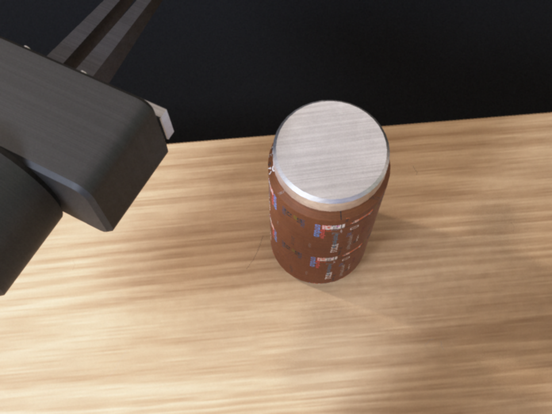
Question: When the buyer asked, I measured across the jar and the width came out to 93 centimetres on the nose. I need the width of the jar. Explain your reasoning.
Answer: 93 centimetres can't be right, so I'll go by the picture.
Distance from the camera ~ 42.0 cm
Opposite edges: (268, 172), (378, 209)
Apparent size = sqrt((378 - 268)**2 + (209 - 172)**2) = 116 px
Focal length ~ 690 px
Actual size = distance from the camera * apparent size / focal length = 42.0 * 116 / 690 = 7.1 cm
